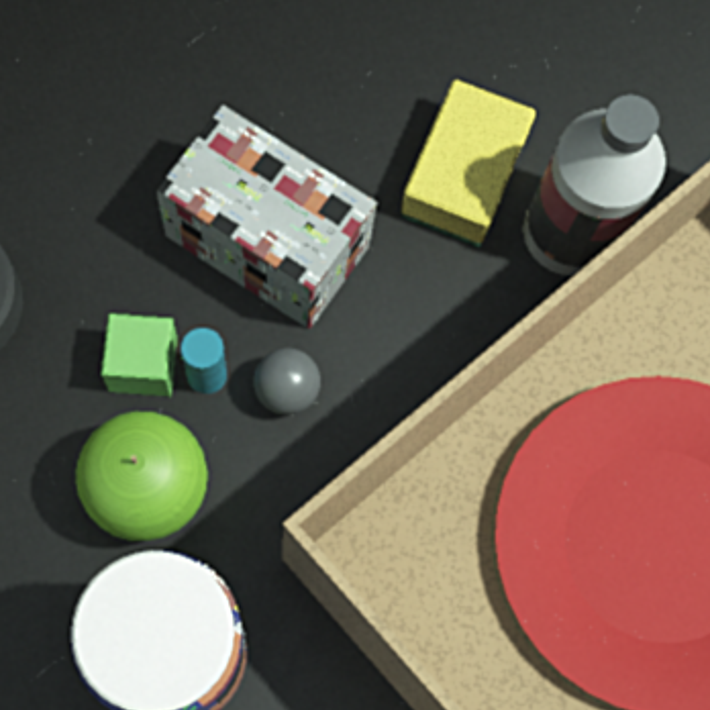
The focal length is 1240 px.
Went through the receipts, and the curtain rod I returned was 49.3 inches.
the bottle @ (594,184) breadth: 2.5 inches.
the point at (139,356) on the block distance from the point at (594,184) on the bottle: 11.6 inches.
